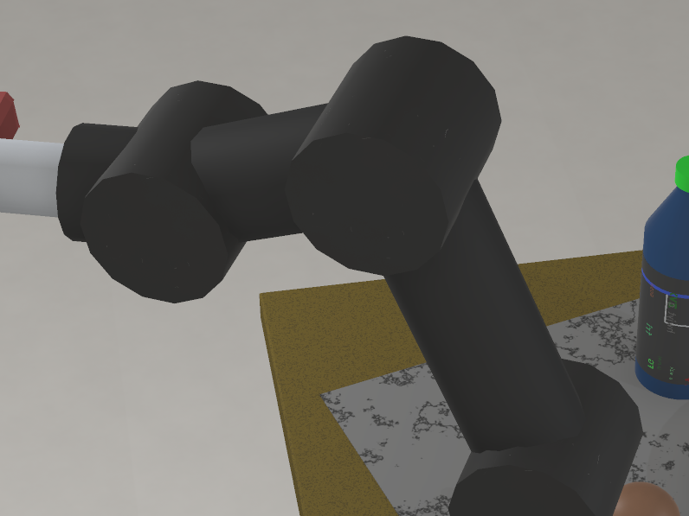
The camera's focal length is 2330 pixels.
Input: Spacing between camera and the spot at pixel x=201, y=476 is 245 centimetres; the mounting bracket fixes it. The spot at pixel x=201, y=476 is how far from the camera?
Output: 245 centimetres.
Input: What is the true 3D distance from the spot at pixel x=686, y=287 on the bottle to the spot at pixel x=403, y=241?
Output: 38 centimetres.
